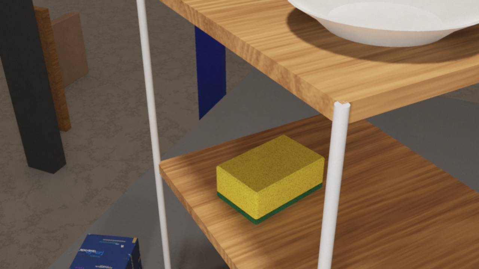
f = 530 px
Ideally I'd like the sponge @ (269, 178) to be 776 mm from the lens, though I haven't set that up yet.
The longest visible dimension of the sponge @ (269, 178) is 109 mm.
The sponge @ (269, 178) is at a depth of 534 mm.
